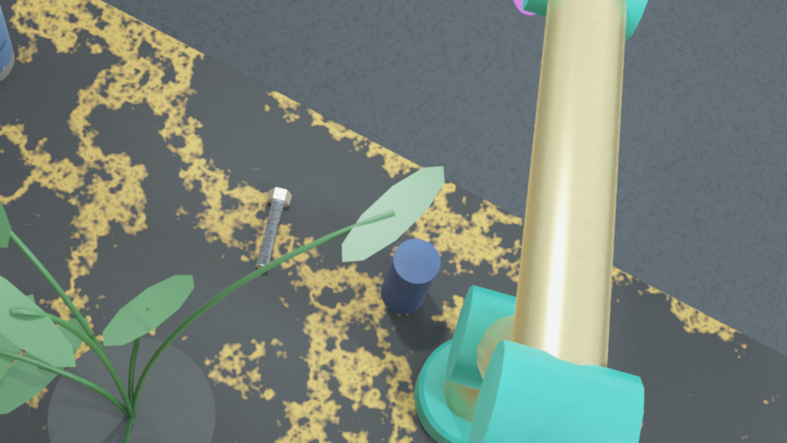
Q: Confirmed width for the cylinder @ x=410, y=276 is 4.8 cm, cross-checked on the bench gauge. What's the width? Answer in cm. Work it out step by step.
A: True span ≈ 4.8 cm (given)
No estimate is needed, so the answer is 4.8 cm.
